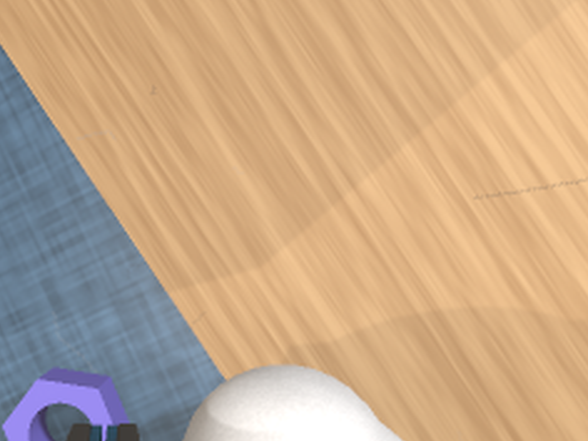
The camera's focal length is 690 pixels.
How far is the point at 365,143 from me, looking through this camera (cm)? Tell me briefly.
16.9 cm, roughly.

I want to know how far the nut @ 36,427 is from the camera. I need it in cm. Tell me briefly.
I'd estimate 15.7 cm.

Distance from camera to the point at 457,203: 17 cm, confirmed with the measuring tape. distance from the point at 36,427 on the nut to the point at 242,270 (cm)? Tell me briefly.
6.3 cm

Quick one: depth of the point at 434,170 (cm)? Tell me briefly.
17 cm.

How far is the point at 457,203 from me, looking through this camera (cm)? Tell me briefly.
It's 17 cm, as stated.

